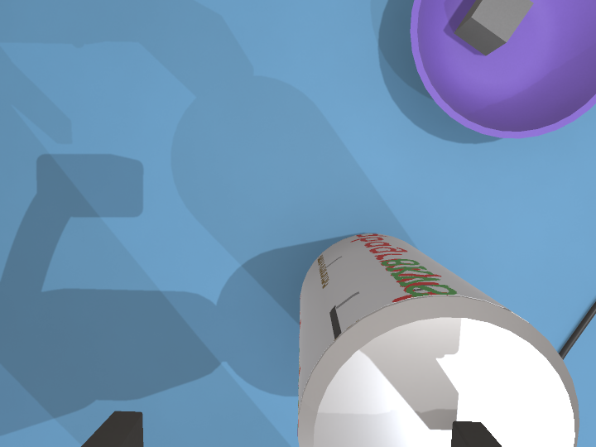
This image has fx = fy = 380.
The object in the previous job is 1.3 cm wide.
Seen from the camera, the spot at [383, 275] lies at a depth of 12.1 cm.
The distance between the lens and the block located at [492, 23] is 16.6 cm.
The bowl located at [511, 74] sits 18.6 cm from the camera.
